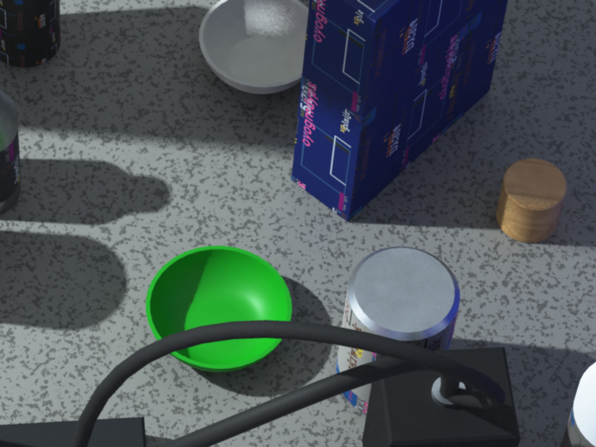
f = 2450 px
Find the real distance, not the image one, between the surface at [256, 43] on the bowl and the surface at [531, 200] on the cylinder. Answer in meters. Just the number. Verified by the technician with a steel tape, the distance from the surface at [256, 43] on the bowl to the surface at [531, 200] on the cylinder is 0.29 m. 0.29
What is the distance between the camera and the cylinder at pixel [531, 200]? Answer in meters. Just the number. 1.95
